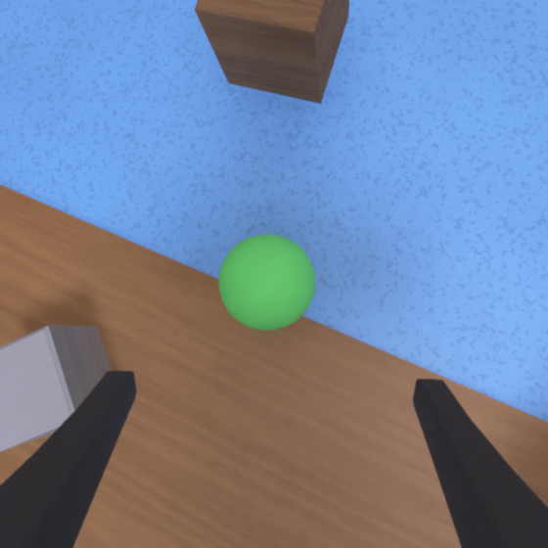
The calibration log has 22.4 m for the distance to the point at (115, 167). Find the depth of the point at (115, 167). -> Roughly 22.4cm. The 22.4 m figure must have the wrong number or unit.
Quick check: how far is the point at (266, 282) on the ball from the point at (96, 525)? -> 14.2cm
